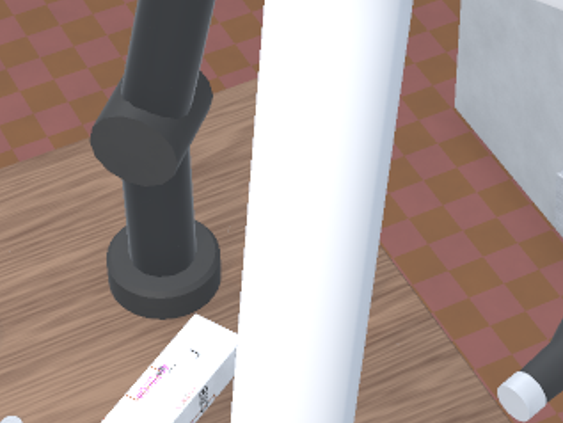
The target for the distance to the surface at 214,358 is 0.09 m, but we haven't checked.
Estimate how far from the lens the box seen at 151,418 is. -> 1.62 m
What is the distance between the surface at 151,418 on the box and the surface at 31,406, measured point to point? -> 0.11 m
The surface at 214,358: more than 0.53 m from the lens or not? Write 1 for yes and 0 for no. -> 1
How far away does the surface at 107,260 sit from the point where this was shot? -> 1.73 m
